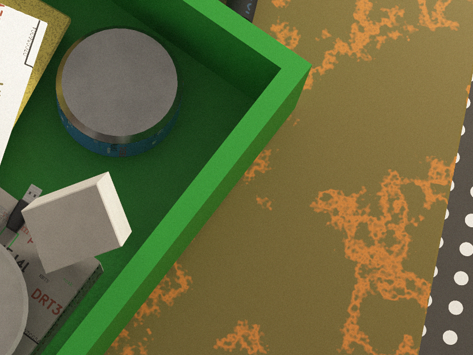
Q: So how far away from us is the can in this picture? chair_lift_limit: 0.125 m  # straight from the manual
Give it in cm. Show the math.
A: True size ≈ 8.4 cm
Opposite edges: (55, 91), (182, 91)
Size in the image = 182 - 55 = 127 px
Focal length ≈ 1300 px
Depth = focal length × true size / size in the image = 1300 × 8.4 / 127 = 86.0 cm
